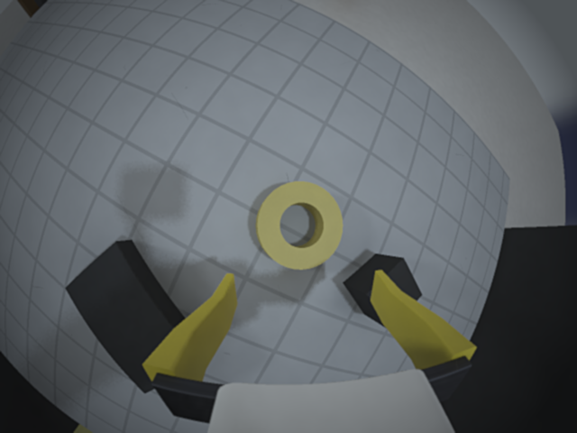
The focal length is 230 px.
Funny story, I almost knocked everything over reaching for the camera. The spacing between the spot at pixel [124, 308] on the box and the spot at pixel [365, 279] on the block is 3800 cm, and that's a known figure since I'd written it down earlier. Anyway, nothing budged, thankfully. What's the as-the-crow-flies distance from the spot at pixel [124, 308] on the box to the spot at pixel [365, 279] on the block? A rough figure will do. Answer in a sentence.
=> I think there's been a mix-up: it looks like 18 cm, not 3800 cm.
